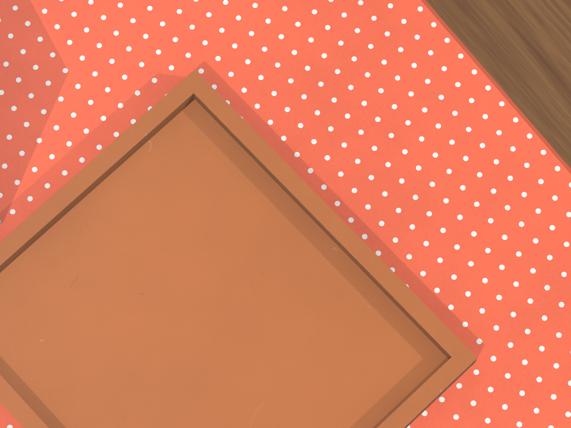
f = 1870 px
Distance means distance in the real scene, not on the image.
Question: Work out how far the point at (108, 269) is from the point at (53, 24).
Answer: Roughly 0.099 m in a straight line.

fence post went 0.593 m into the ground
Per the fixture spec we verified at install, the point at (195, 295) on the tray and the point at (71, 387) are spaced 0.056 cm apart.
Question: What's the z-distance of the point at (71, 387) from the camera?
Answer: It's roughly 0.676 m from the lens.

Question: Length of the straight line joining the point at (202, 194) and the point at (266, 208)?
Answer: ~0.024 m

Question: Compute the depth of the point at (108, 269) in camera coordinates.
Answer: Its depth is about 0.687 m.

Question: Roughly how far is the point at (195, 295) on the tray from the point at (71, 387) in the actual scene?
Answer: Roughly 0.056 m. The 0.056 cm figure must have the wrong number or unit.

